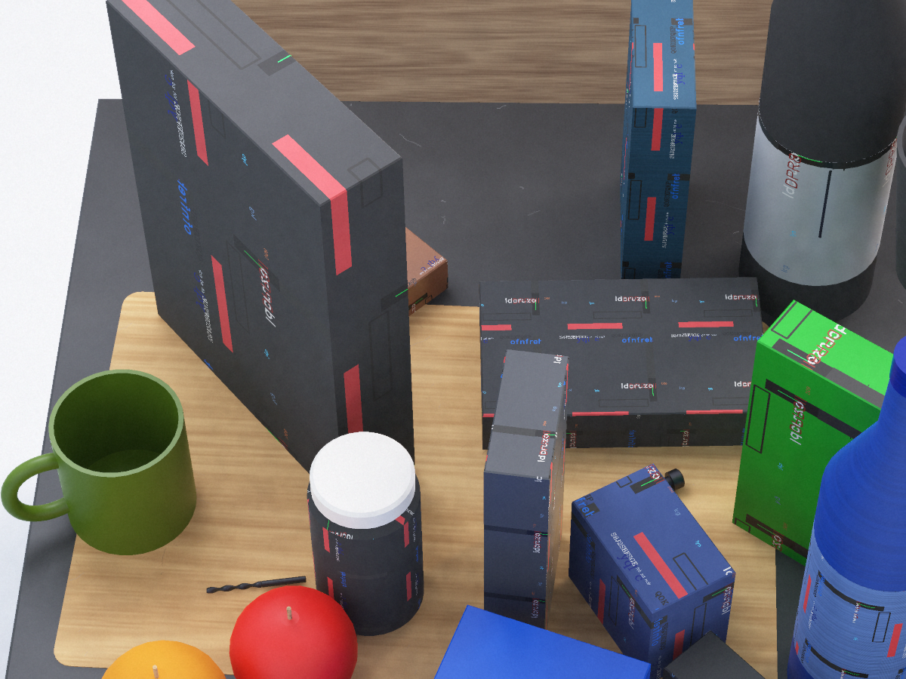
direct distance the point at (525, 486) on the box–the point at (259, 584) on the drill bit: 0.23 m.
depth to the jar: 1.35 m.
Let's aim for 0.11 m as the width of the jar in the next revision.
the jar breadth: 0.06 m.
